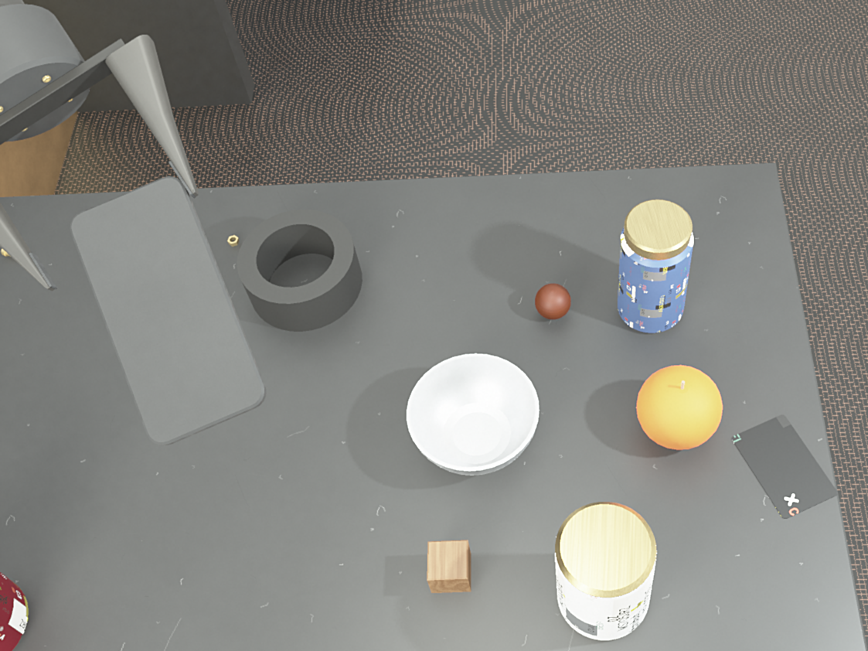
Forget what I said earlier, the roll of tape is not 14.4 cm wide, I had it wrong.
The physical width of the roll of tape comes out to 10.8 cm.
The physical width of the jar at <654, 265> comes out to 6.1 cm.
